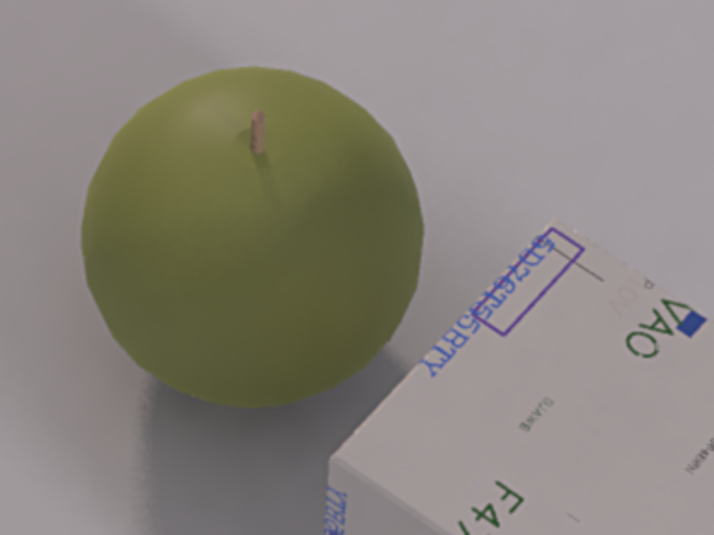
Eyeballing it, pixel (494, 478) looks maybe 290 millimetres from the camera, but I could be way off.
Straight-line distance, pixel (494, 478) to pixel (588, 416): 21 millimetres.
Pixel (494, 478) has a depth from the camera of 1138 millimetres.
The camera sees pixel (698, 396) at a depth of 1148 millimetres.
